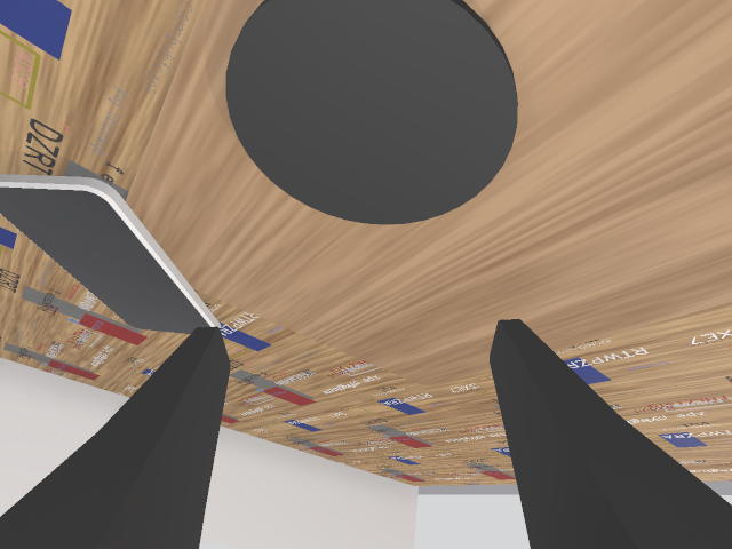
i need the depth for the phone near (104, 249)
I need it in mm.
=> 243 mm
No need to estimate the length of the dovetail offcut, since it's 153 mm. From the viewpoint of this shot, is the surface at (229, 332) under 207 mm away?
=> no
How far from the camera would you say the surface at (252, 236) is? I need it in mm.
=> 225 mm
